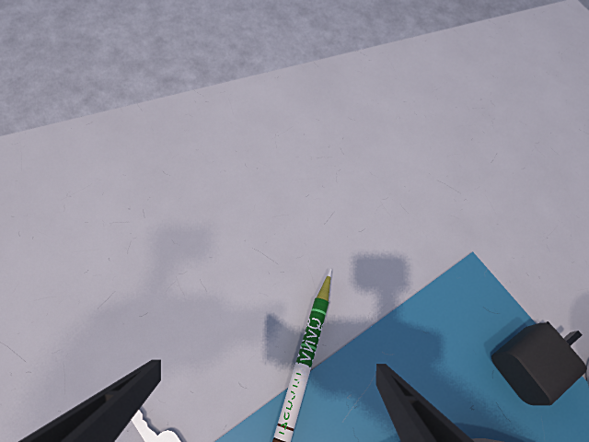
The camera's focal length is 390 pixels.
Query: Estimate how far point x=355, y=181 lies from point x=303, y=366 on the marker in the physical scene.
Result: 170 millimetres
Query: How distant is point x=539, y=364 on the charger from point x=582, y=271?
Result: 126 millimetres
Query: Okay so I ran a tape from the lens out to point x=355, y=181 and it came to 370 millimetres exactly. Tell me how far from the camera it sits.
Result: 370 millimetres
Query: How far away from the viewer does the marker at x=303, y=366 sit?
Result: 279 millimetres
